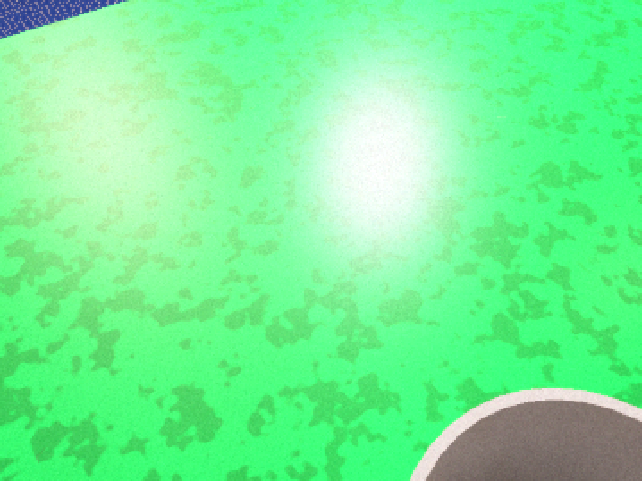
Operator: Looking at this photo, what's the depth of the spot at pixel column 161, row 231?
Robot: approx. 0.29 m
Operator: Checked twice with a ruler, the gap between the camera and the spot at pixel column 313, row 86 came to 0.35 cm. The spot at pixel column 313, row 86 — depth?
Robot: It looks closer to 0.354 m, so I'd double-check that 0.35 cm.
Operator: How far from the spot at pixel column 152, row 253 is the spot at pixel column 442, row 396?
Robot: approx. 0.141 m
